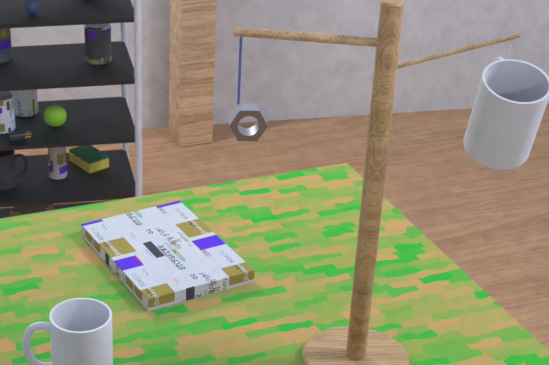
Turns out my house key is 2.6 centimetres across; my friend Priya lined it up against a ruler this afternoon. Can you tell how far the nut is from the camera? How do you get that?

True span ≈ 4.3 cm
Opposite edges: (228, 122), (266, 122)
Span in the image = 266 - 228 = 38 px
Focal length ≈ 1180 px
Distance from the camera = focal length · true span / span in the image = 1180 · 4.3 / 38 = 133.5 cm
